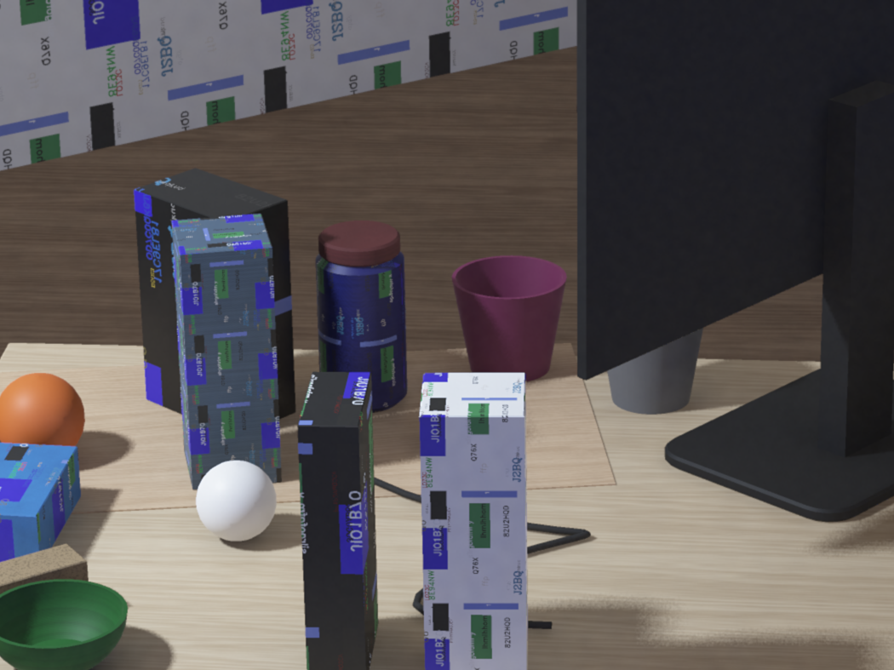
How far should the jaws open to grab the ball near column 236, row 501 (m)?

0.06 m

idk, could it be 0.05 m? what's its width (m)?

0.06 m

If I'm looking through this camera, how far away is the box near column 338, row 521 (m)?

2.08 m

